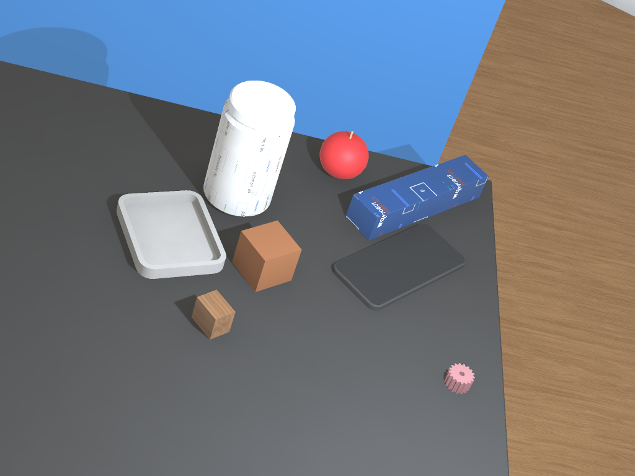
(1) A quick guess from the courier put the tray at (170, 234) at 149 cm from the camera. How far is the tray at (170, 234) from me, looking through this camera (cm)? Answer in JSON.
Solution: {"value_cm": 140}
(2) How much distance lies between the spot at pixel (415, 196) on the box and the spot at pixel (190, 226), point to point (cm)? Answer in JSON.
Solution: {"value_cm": 28}
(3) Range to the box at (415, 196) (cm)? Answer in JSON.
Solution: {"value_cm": 150}
